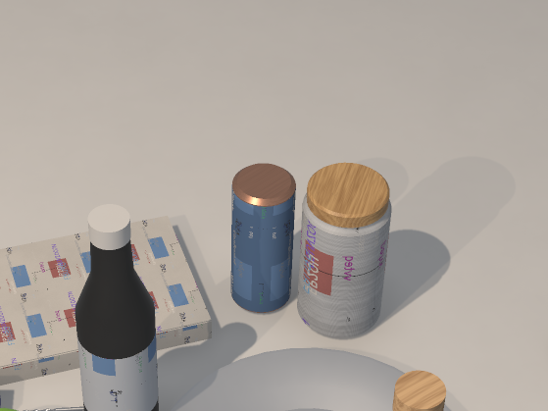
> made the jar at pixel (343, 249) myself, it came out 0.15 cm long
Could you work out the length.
That 0.15 cm doesn't fit this picture. I'd estimate 0.15 m.
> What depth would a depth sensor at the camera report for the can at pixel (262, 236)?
Roughly 1.29 m.
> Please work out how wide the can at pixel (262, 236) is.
Roughly 0.05 m.
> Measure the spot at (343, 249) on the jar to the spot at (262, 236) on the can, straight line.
Roughly 0.07 m.
